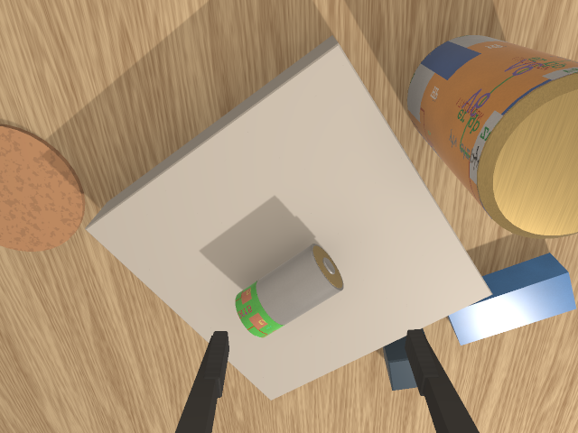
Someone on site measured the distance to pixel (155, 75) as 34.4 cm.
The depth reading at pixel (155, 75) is 34.4 cm.
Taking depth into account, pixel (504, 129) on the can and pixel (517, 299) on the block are 26.8 cm apart.
